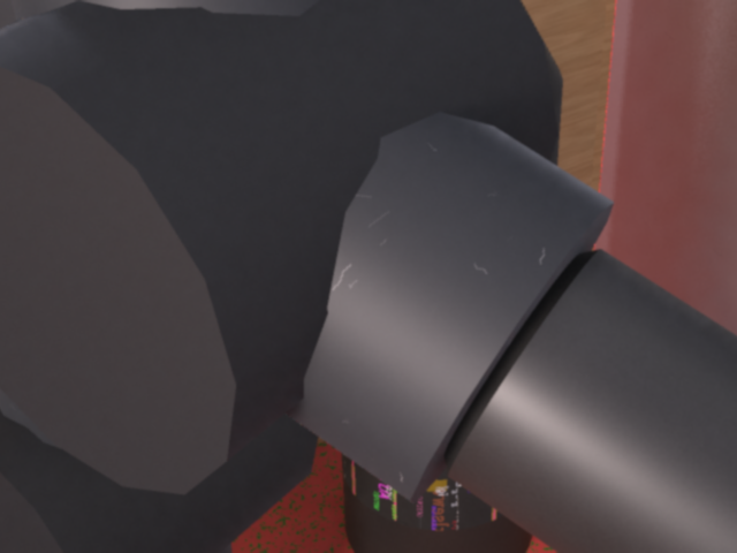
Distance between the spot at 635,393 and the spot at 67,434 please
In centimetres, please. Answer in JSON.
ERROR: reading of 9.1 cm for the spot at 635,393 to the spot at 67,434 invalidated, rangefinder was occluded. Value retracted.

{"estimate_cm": 11.8}

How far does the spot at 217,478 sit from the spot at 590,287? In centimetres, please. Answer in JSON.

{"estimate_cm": 21.1}

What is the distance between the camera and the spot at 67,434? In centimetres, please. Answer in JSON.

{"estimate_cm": 29.7}

